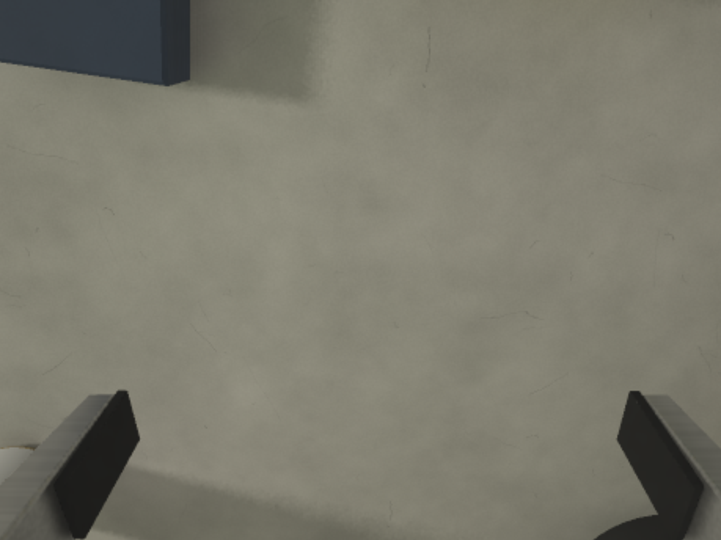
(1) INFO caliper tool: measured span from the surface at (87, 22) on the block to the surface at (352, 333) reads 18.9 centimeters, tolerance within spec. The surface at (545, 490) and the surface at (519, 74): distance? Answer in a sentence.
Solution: I get 26.2 centimeters.
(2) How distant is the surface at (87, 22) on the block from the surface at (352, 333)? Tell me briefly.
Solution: Straight line: 18.9 centimeters.
